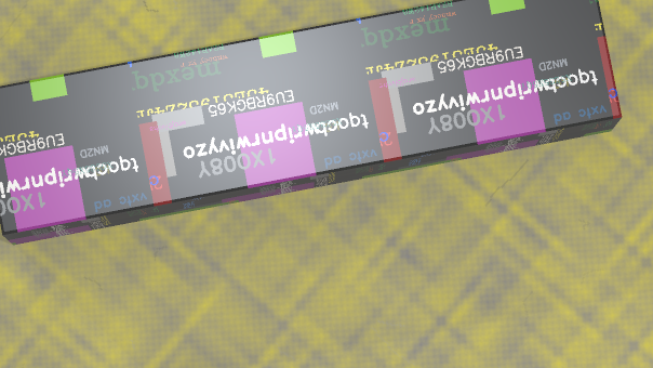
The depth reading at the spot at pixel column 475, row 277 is 103.6 cm.
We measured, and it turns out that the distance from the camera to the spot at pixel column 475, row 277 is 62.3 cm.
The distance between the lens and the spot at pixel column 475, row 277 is 62.3 cm.
